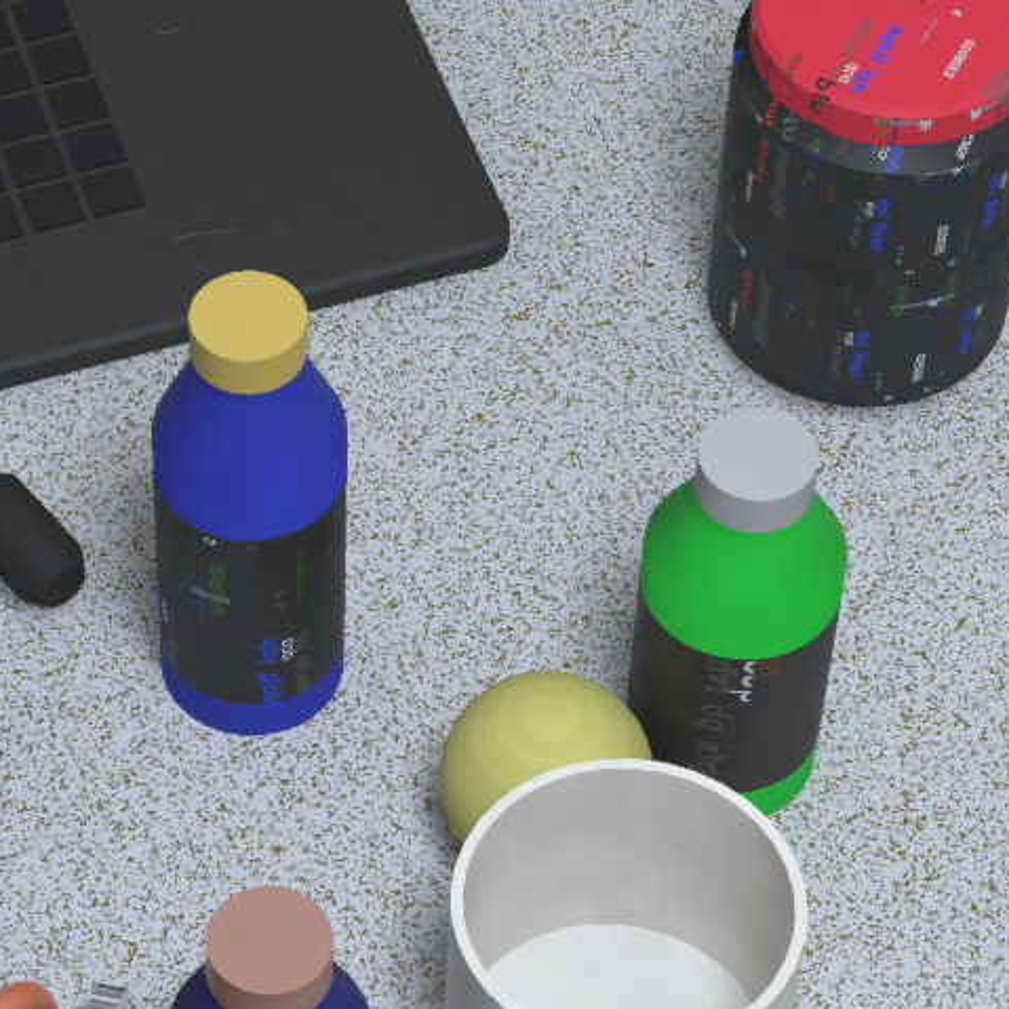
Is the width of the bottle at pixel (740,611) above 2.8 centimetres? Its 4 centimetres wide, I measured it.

yes

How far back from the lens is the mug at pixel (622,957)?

approx. 92.7 centimetres

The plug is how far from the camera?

approx. 98.3 centimetres

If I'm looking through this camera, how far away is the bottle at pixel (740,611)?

approx. 88.9 centimetres

